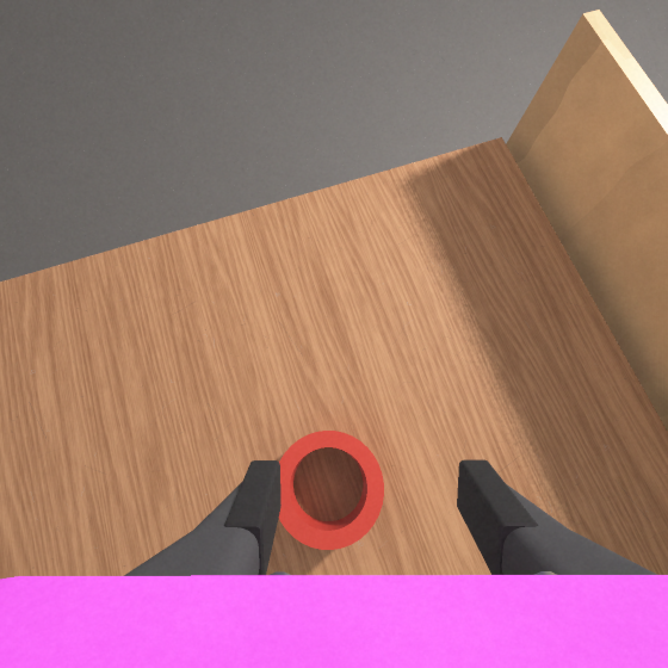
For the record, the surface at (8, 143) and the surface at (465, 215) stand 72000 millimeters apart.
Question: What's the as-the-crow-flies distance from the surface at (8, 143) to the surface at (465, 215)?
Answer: It looks closer to 1789 millimeters, so I'd double-check that 72000 millimeters.

